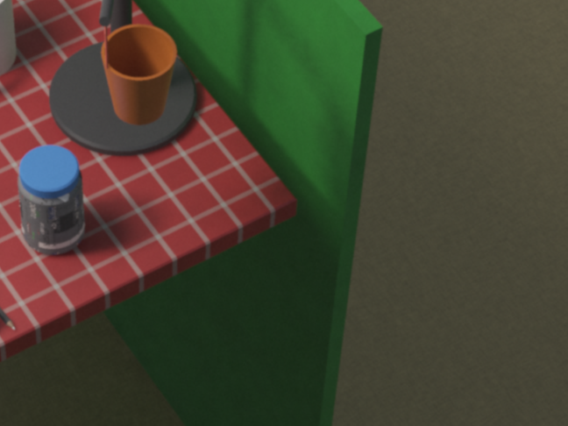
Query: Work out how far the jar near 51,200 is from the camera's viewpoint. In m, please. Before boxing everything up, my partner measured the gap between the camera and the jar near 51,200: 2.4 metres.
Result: 2.4
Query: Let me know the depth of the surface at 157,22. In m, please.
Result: 2.91
